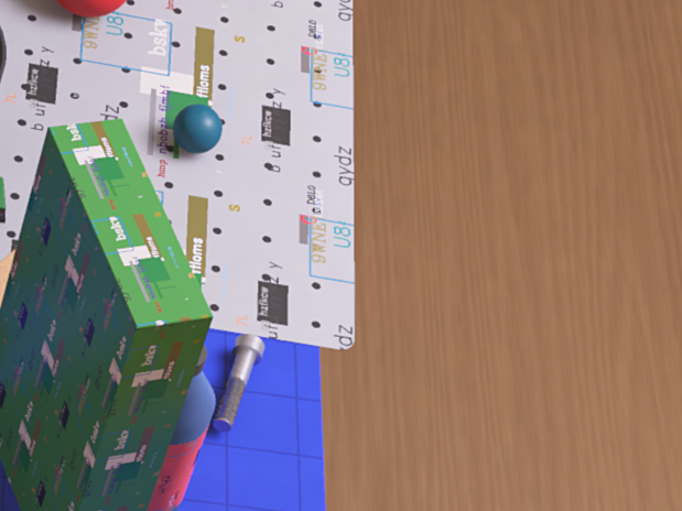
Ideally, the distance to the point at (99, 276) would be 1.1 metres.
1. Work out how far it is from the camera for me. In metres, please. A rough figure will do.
Around 2.1 metres.
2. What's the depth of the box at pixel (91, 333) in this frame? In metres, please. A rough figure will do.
Around 2.2 metres.
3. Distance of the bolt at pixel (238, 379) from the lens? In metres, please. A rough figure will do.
Around 2.5 metres.
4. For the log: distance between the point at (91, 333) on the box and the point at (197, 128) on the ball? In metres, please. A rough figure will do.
Around 0.5 metres.
